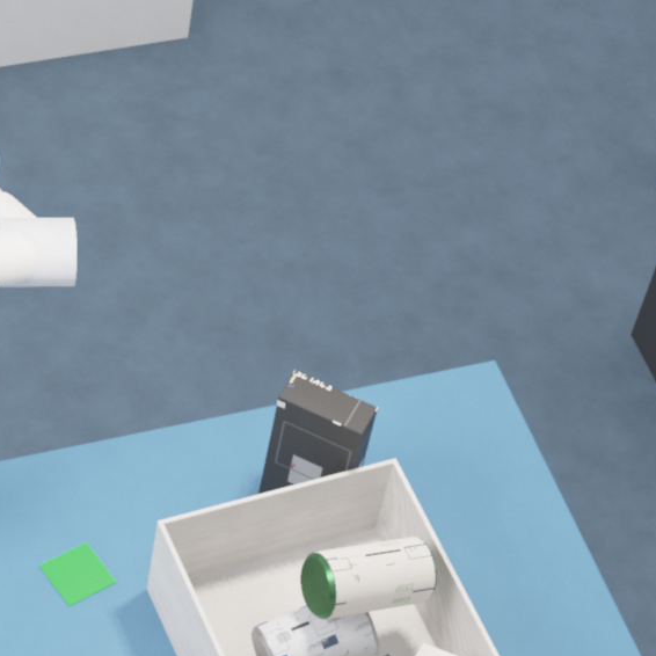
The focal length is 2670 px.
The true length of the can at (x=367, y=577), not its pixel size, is 0.13 m.
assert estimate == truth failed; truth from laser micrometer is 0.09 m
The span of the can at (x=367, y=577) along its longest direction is 0.09 m.
